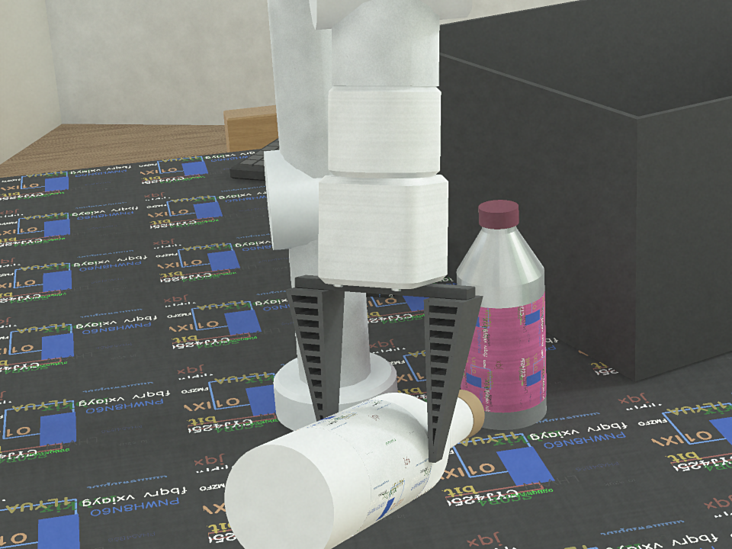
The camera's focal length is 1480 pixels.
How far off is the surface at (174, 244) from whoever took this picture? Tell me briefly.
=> That's 158.1cm.
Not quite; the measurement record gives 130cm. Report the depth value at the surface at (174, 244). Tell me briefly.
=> The stated value is 130cm.
